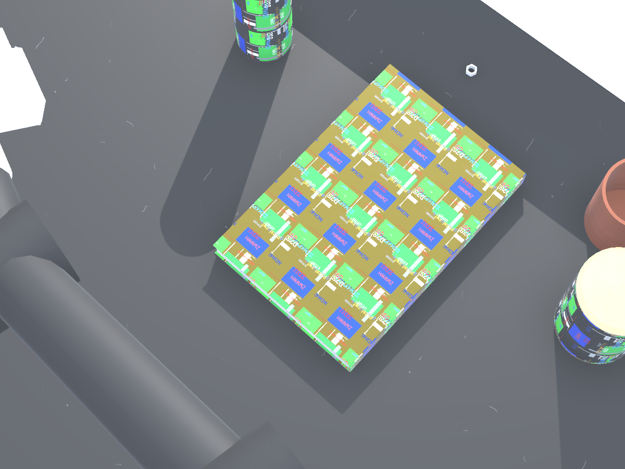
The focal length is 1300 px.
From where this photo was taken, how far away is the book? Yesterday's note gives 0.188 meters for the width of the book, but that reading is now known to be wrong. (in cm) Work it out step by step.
Real span: about 16.5 cm
Edge pixels: (303, 152), (438, 275)
Apparent span = sqrt((438 - 303)^2 + (275 - 152)^2) = 183 px
Depth = focal length * real span / apparent span = 1300 * 16.5 / 183 = 117.2 cm
